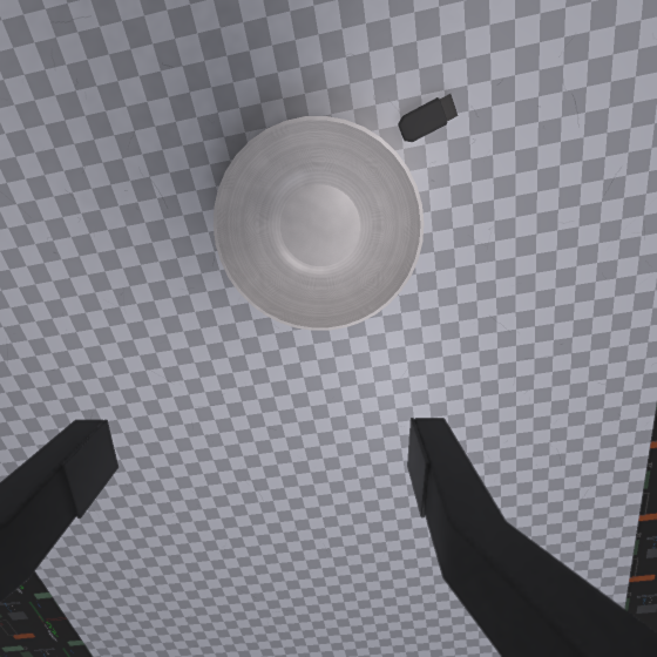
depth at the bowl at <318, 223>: 40 centimeters.
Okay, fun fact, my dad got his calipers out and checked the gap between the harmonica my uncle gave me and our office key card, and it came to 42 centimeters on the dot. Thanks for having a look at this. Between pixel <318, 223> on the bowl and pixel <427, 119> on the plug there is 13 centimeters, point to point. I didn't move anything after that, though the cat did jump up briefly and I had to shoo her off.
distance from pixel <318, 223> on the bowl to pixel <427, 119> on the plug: 13 centimeters.
